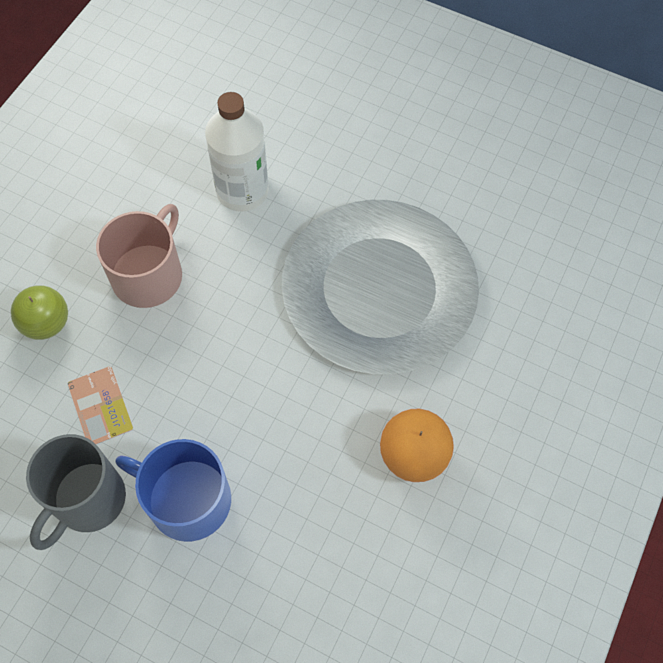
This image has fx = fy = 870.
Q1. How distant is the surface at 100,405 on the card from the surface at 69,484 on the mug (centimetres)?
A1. 9.7

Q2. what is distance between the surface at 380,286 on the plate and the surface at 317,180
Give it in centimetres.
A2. 17.9

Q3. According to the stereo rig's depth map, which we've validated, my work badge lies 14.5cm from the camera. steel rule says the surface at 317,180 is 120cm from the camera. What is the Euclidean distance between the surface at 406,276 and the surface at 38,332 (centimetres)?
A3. 46.8

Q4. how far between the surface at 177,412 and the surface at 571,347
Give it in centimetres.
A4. 50.1

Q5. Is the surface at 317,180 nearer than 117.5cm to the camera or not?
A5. no

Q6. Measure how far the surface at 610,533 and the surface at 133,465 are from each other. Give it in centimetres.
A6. 55

